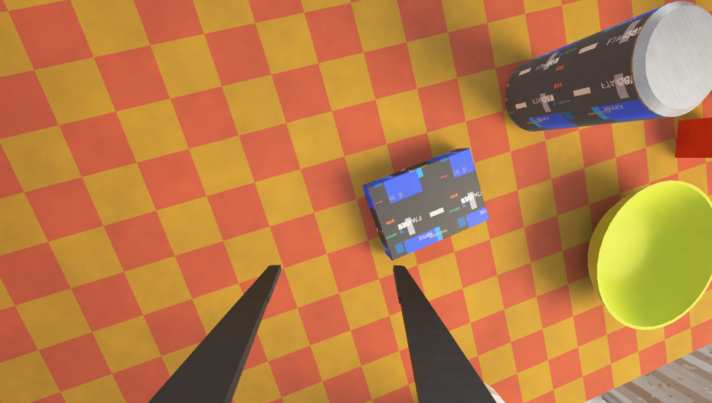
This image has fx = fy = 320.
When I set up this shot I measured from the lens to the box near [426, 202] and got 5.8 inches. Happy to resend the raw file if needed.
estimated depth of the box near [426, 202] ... 5.8 inches
